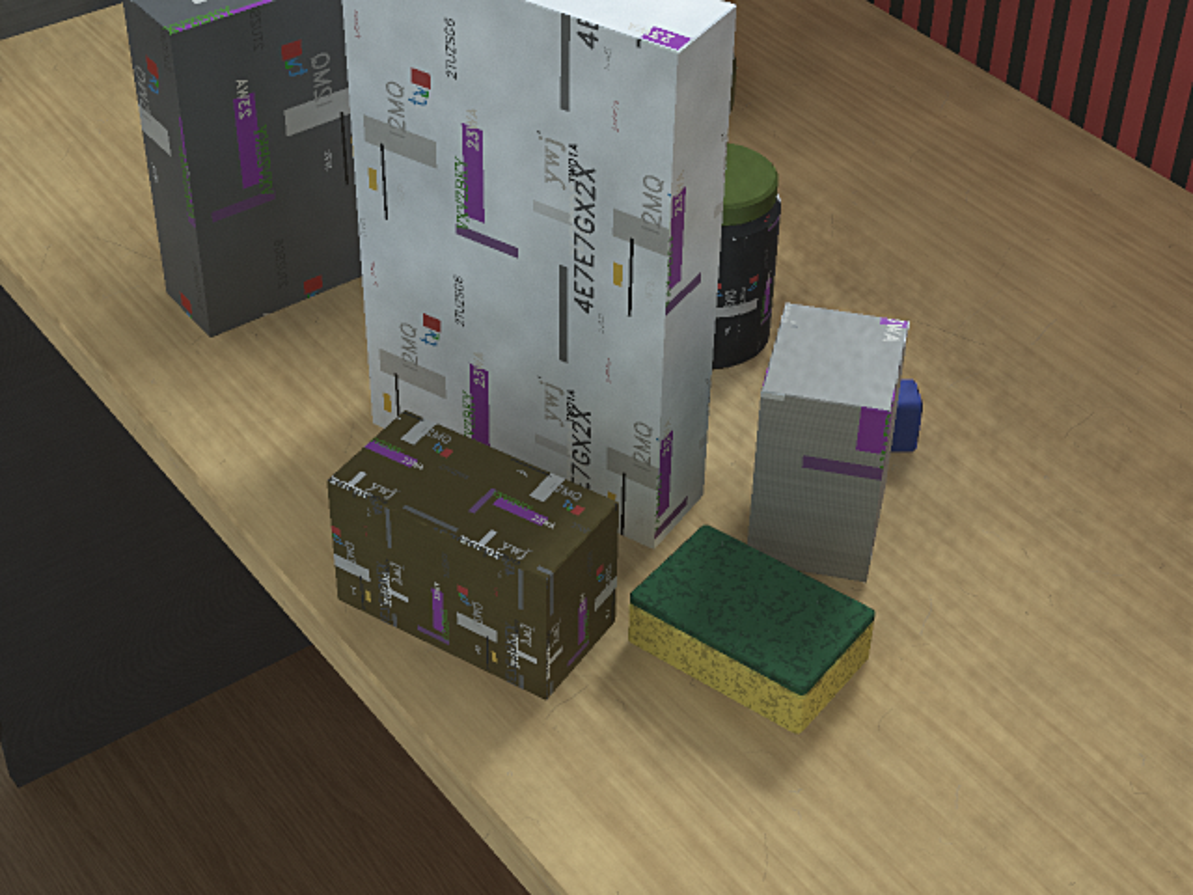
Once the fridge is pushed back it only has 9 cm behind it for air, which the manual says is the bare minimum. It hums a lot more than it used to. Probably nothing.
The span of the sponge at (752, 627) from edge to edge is 7.6 cm.
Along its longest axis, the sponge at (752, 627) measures 11.3 cm.
